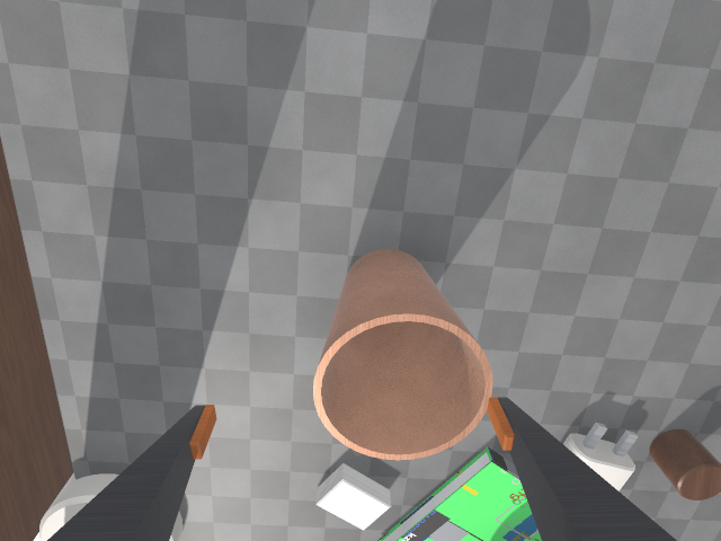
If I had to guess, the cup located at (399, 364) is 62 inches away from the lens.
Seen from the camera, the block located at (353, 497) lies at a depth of 11.8 inches.
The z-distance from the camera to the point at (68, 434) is 11.5 inches.
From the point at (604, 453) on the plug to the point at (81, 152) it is 13.7 inches.
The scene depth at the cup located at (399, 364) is 9 inches.
